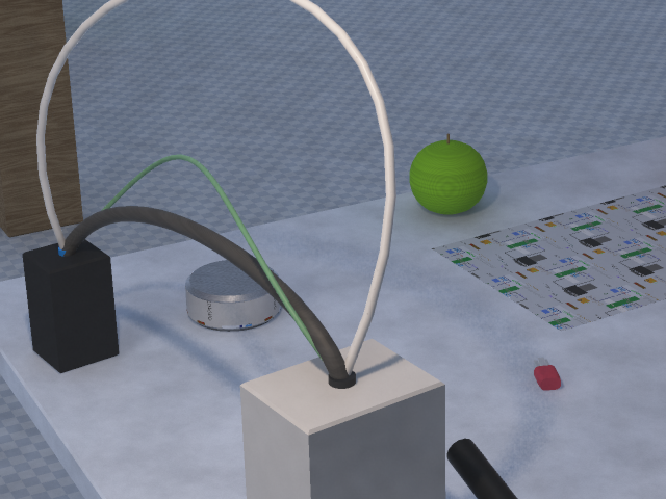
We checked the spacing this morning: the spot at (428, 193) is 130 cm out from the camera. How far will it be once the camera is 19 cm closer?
111 cm.
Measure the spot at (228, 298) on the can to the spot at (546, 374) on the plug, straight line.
21.8 cm.
